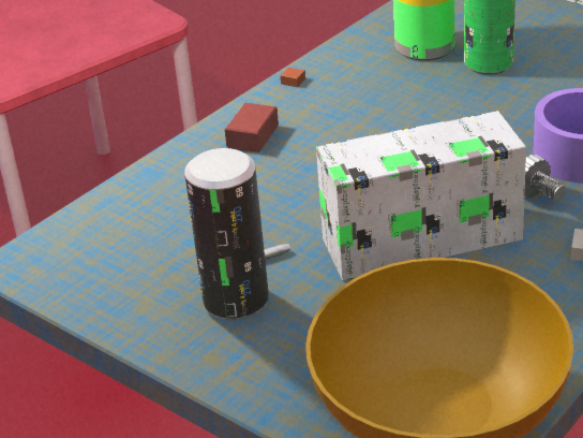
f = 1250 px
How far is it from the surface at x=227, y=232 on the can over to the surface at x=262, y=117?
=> ~283 millimeters
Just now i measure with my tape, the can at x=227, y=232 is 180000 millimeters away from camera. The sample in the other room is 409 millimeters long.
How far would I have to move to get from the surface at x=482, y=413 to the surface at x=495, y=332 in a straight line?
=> ~71 millimeters
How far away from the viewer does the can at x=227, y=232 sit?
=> 180000 millimeters can't be right. It looks like about 960 millimeters.
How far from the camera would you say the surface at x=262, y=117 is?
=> ~1221 millimeters
